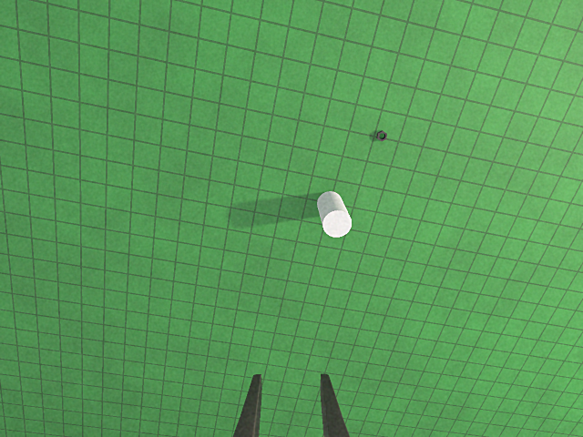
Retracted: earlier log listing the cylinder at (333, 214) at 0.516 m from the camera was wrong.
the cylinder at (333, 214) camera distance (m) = 0.343
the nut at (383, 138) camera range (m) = 0.372
